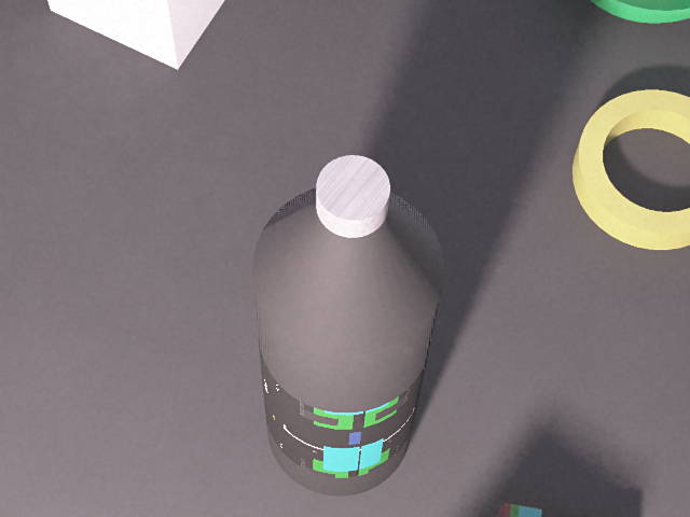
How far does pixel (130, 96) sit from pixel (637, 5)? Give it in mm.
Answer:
359
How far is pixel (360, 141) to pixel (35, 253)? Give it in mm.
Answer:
226
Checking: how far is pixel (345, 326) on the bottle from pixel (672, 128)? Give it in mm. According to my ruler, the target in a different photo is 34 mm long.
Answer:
412
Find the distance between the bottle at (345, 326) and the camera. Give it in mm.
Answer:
604
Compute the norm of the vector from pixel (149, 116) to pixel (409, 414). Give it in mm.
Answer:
309
